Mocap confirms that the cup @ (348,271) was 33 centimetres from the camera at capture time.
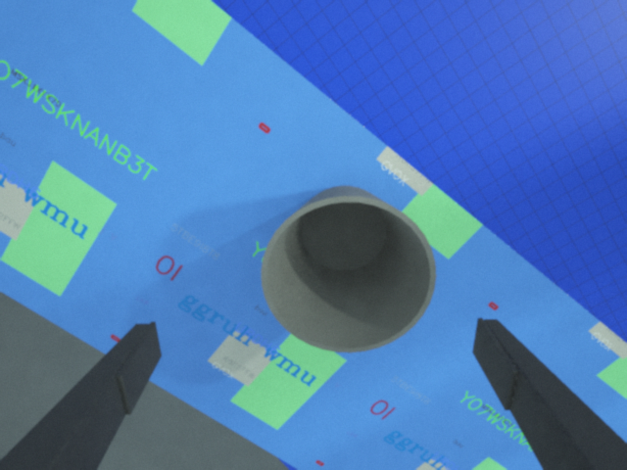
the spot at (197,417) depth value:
180.2 centimetres
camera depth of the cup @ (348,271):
33 centimetres
